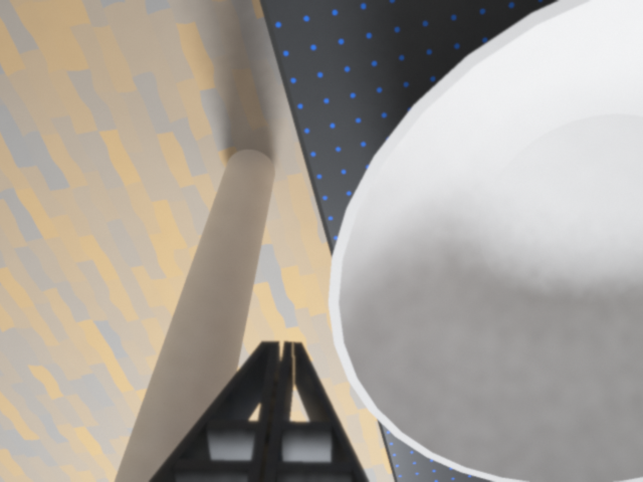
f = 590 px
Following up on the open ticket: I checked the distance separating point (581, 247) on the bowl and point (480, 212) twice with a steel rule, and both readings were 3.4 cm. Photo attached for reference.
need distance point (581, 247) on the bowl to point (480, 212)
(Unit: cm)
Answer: 3.4 cm.
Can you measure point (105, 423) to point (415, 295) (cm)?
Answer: About 115.7 cm.
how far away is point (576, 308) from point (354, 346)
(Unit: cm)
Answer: About 8.1 cm.
